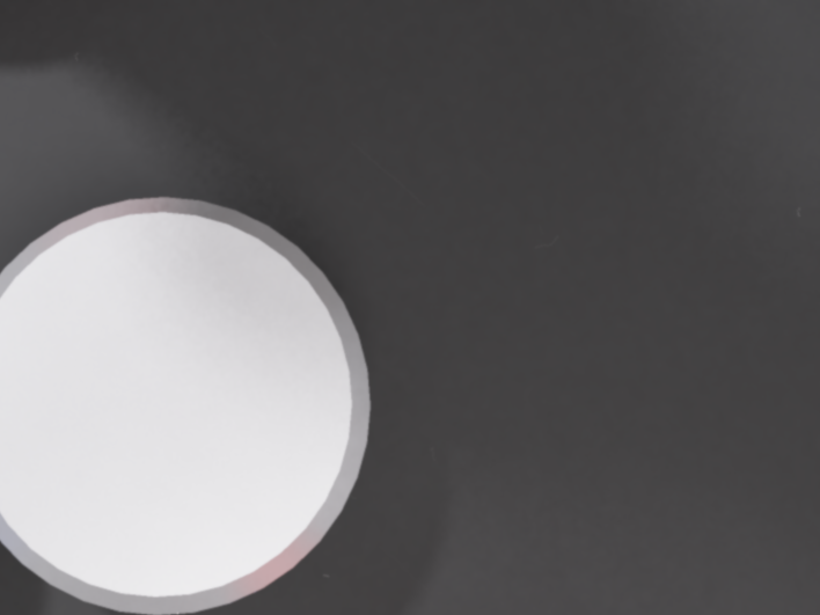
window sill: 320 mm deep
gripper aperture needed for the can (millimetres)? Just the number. 84
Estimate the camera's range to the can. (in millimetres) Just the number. 266
